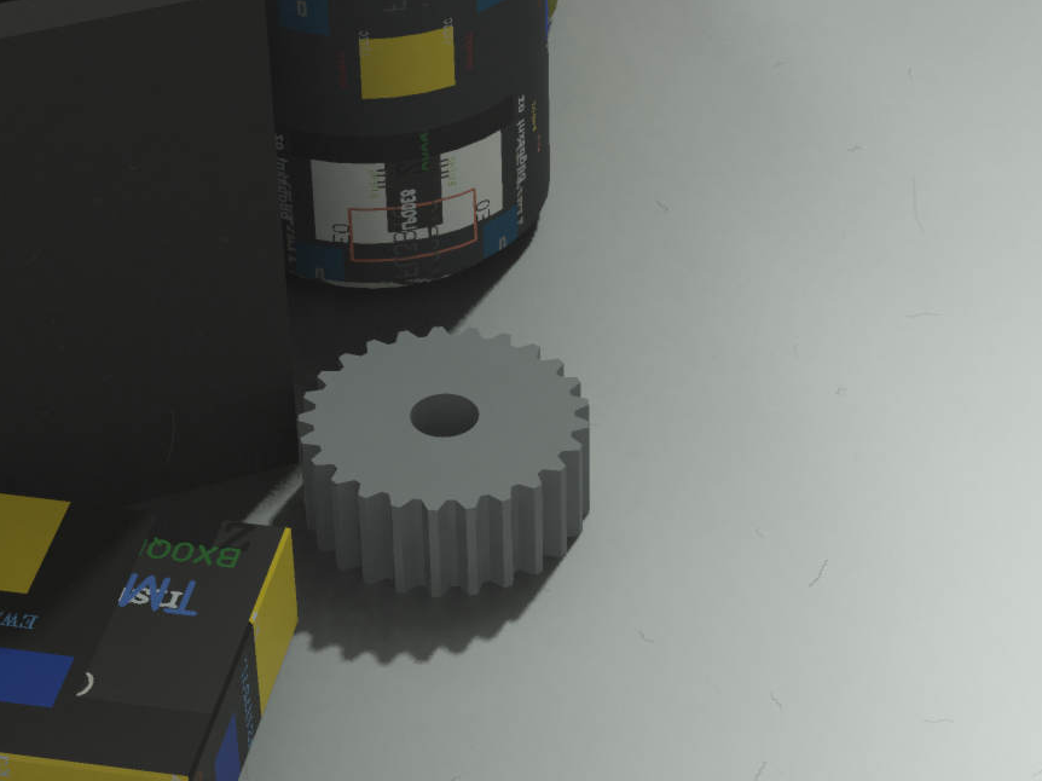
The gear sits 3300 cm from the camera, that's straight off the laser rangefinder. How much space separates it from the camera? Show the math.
3300 cm can't be right, so I'll go by the picture.
Real span ≈ 5.9 cm
Endpoints: (301, 461), (589, 461)
Apparent span = 589 - 301 = 288 px
Focal length ≈ 3310 px
Depth = focal length · real span / apparent span = 3310 · 5.9 / 288 = 67.8 cm
